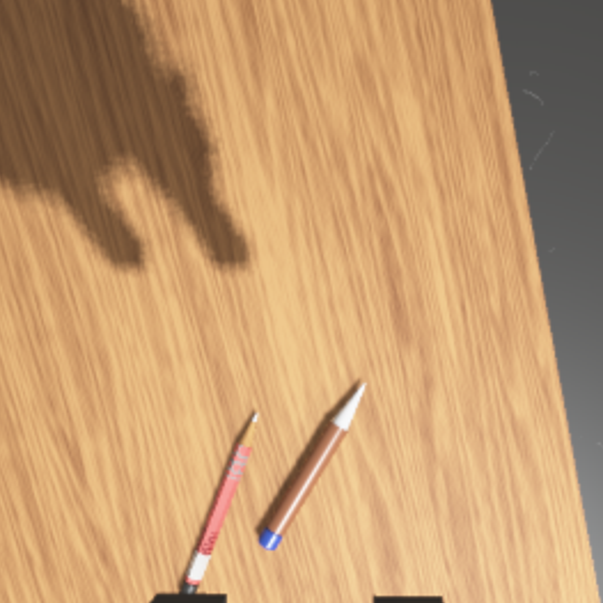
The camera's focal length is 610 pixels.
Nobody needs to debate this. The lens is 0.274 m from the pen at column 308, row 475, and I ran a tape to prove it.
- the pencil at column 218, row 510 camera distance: 0.277 m
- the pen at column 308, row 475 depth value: 0.274 m
